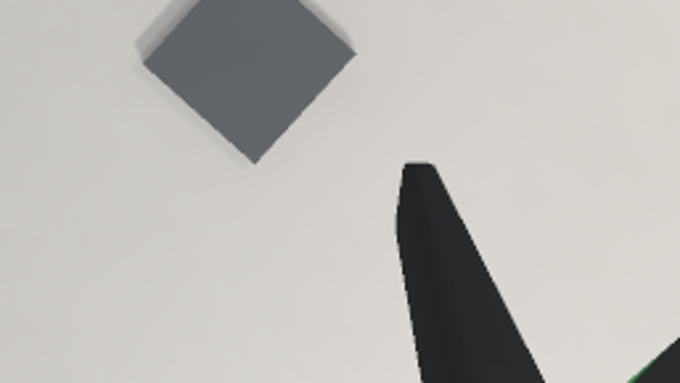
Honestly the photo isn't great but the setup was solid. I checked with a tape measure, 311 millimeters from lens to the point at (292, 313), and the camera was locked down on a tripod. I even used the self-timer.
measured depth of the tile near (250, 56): 291 millimeters
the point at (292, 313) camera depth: 311 millimeters
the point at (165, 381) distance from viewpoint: 311 millimeters
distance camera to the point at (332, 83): 299 millimeters
